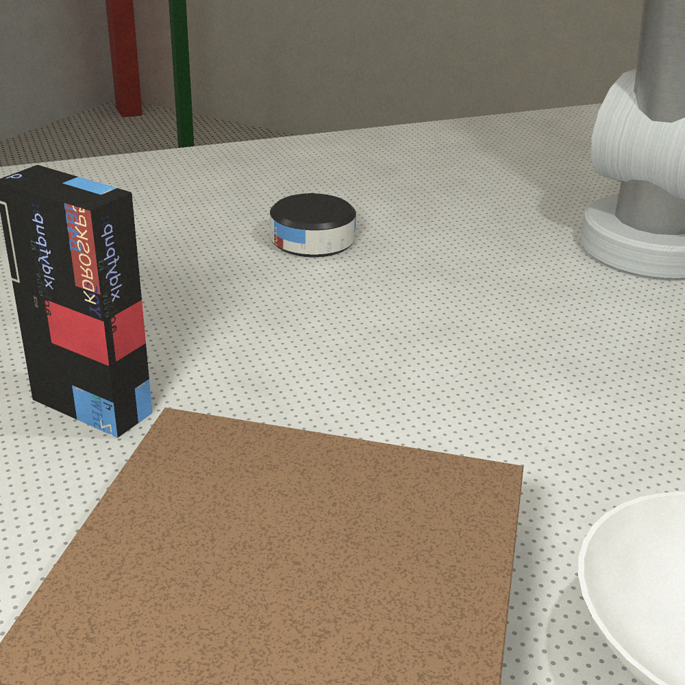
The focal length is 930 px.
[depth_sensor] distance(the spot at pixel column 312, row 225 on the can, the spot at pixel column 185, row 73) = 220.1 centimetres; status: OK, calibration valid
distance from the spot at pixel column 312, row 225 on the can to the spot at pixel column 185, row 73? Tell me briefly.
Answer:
Straight line: 220.1 centimetres.
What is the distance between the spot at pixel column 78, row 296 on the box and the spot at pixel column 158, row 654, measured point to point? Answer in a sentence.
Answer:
It comes to 27.1 centimetres.
